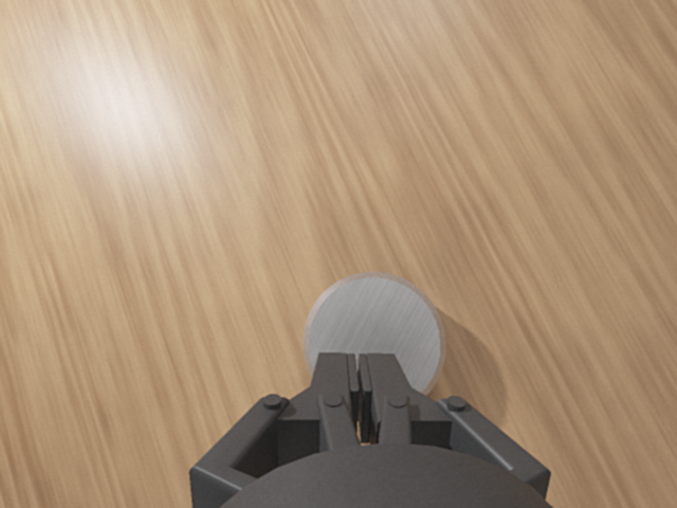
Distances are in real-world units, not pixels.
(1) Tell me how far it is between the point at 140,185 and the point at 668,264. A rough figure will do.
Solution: 37 cm
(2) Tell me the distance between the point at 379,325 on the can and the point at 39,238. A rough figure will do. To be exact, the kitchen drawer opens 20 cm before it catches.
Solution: 26 cm
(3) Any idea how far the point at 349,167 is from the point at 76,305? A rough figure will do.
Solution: 22 cm
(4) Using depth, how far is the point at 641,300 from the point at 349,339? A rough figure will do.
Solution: 19 cm
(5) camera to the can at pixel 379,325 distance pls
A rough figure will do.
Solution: 23 cm
